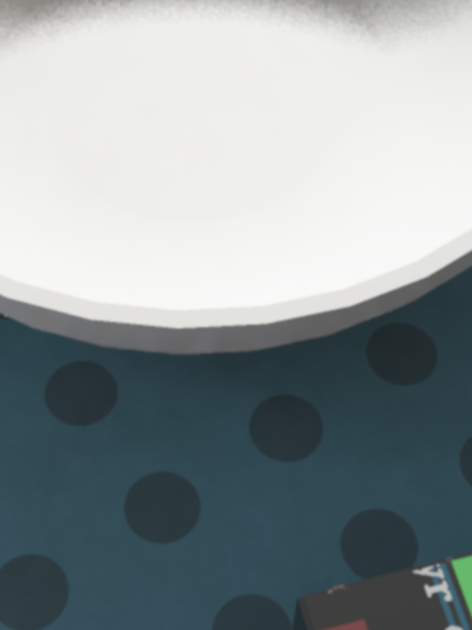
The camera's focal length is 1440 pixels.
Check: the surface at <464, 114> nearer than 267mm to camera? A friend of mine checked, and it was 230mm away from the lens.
Yes.
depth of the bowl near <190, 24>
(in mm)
247mm.
